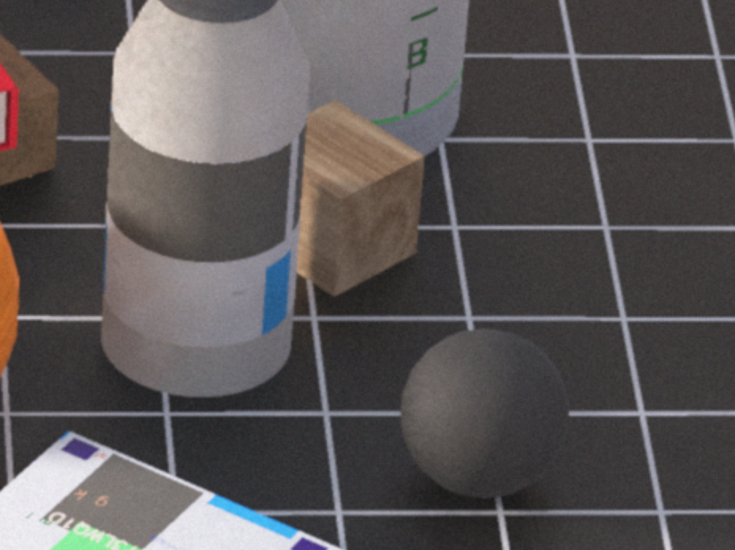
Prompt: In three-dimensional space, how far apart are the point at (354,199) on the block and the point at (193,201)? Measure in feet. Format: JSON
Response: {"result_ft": 0.2}

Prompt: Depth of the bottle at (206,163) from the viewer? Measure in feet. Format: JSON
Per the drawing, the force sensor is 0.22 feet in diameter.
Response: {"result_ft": 4.7}

